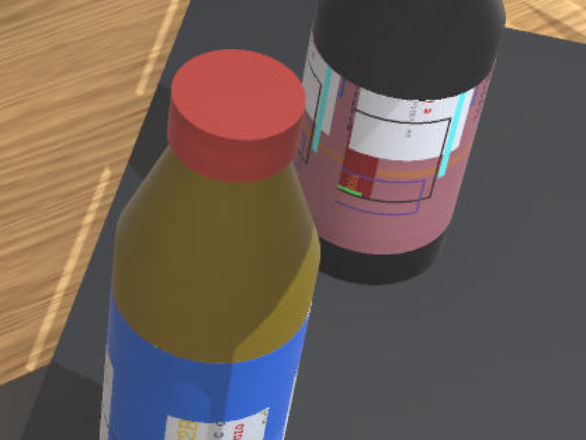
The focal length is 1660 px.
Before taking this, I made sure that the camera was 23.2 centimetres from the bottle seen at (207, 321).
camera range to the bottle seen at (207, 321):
23.2 centimetres.
